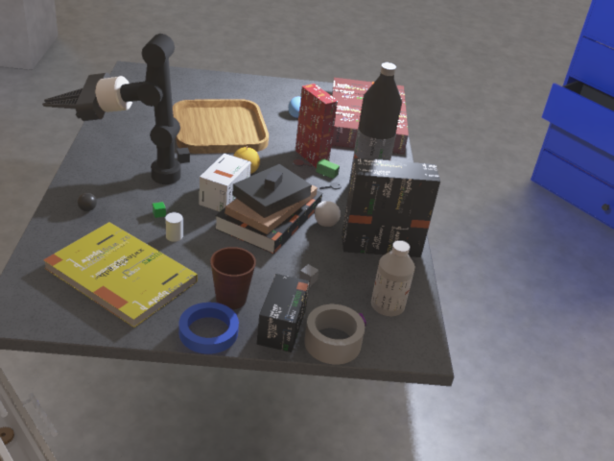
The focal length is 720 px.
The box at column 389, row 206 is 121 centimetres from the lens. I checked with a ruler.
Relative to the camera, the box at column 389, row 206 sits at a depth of 121 centimetres.
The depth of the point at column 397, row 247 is 110 centimetres.
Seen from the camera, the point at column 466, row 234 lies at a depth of 224 centimetres.
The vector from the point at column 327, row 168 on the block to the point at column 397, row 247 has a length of 39 centimetres.
